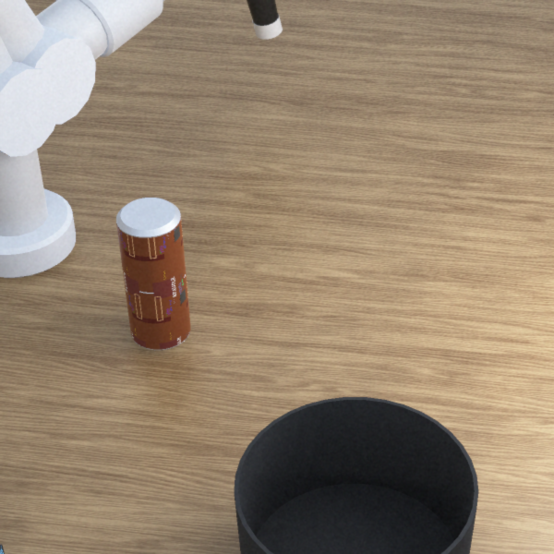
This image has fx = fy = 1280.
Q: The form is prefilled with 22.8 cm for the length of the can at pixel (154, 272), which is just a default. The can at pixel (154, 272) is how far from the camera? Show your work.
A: Real size ≈ 13.8 cm
Opposite edges: (146, 197), (162, 349)
Size in pixels = √((162 − 146)² + (349 − 197)²) = 153 px
Distance = focal length × real size ÷ size in pixels = 1280 × 13.8 ÷ 153 = 115.5 cm
